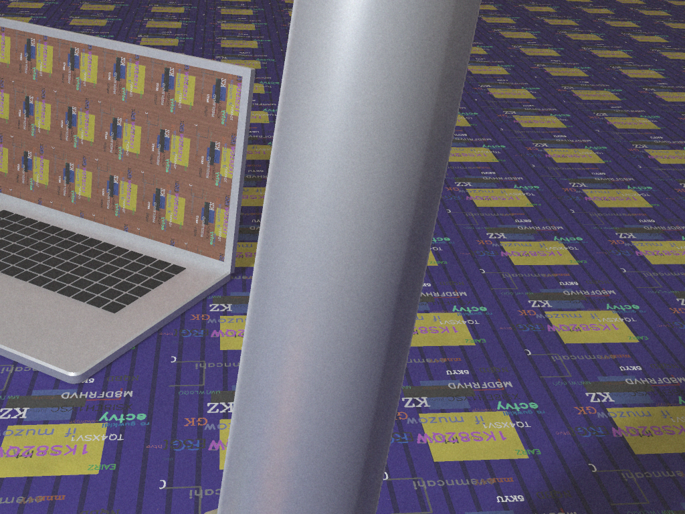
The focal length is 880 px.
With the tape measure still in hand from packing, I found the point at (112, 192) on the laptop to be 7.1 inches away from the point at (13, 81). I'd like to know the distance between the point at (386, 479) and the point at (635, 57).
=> About 62 inches.
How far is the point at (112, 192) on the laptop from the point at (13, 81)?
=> 7.1 inches.
